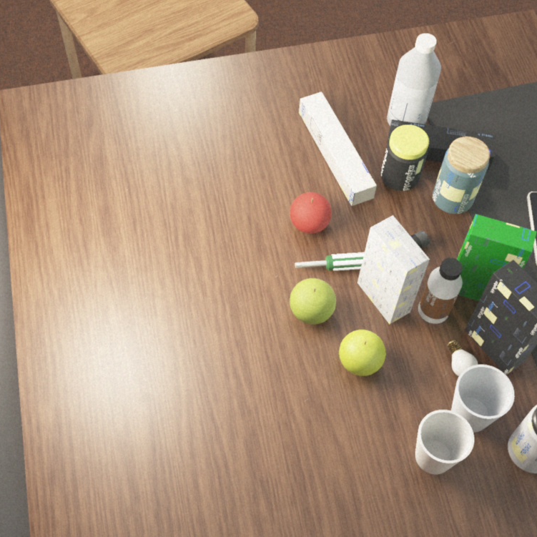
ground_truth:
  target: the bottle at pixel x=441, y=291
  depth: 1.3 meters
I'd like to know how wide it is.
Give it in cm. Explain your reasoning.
Distance ≈ 130.0 cm (as stated)
Edge pixels: (427, 284), (457, 296)
Apparent size = √((457 - 427)² + (296 - 284)²) = 32 px
Focal length ≈ 890 px
Physical size = distance × apparent size / focal length = 130.0 × 32 / 890 = 4.7 cm
